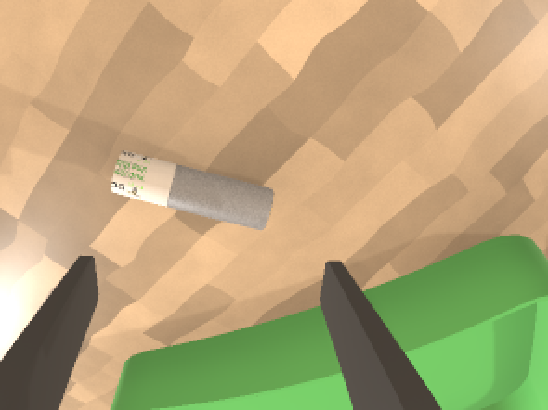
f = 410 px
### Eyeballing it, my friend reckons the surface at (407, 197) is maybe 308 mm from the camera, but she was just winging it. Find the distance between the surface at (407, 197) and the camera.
186 mm.

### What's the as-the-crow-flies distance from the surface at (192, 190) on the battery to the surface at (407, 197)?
98 mm.

